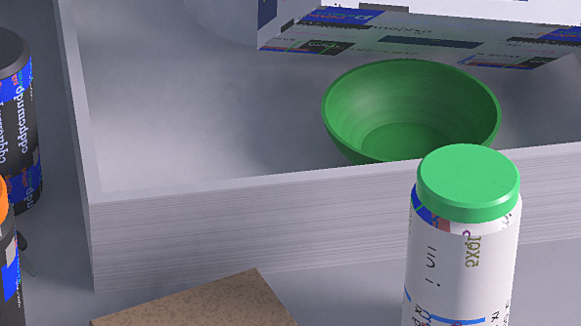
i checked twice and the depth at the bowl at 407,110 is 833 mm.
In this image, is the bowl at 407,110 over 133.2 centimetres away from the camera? No.
